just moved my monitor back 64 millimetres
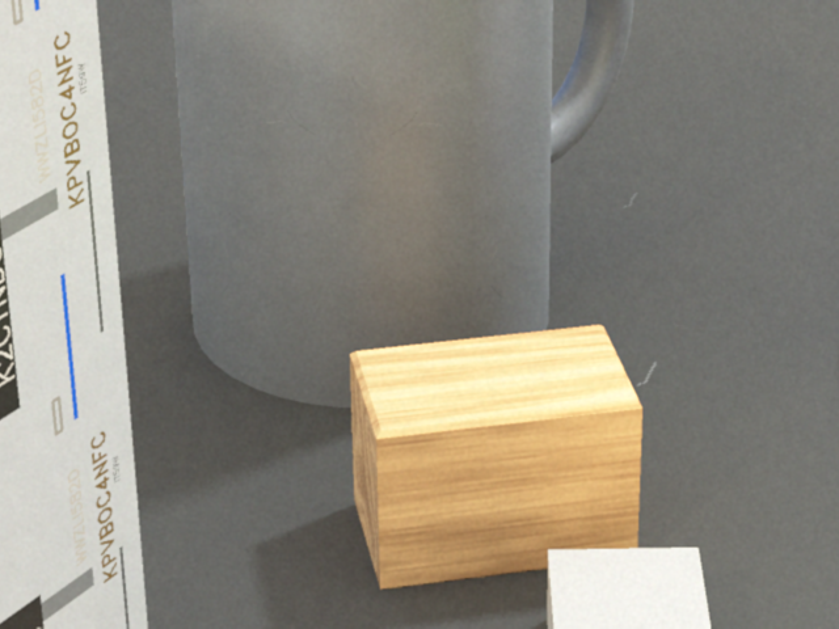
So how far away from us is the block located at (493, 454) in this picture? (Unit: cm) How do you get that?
True size ≈ 5.1 cm
Edge pixels: (354, 472), (640, 441)
Size in pixels = √((640 - 354)² + (472 - 441)²) = 288 px
Focal length ≈ 2640 px
Depth = focal length · true size / size in pixels = 2640 · 5.1 / 288 = 46.7 cm
